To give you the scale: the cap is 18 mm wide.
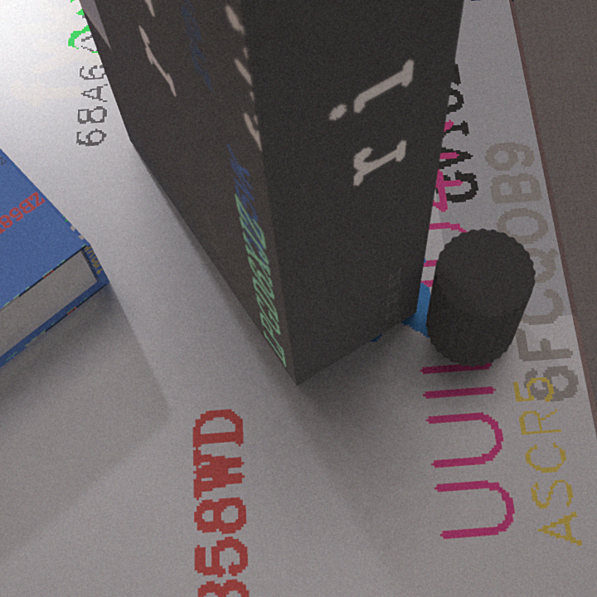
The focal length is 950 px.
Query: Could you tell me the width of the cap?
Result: 18 mm
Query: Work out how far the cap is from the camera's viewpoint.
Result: About 180 mm
